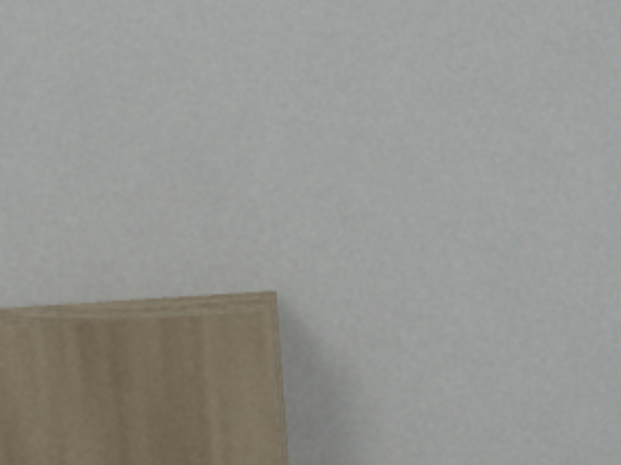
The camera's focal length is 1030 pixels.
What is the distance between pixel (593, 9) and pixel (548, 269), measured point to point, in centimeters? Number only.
2.7
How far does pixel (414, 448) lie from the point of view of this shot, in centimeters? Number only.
10.8
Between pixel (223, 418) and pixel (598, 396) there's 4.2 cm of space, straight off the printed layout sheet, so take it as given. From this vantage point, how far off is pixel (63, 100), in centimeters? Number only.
10.6
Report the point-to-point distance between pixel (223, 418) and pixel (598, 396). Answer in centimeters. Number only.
4.2
